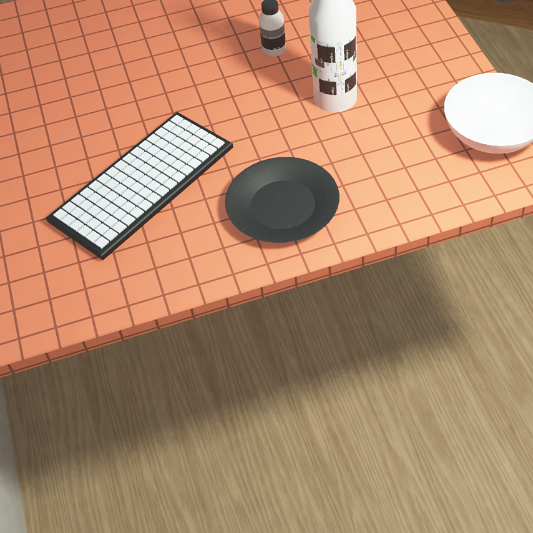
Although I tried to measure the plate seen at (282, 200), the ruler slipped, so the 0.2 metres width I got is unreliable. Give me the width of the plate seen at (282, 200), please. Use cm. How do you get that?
Distance from the camera ≈ 148.7 cm
Opposite edges: (225, 199), (339, 199)
Size in the image = 339 - 225 = 114 px
Focal length ≈ 940 px
True size = distance from the camera × size in the image / focal length = 148.7 × 114 / 940 = 18.0 cm
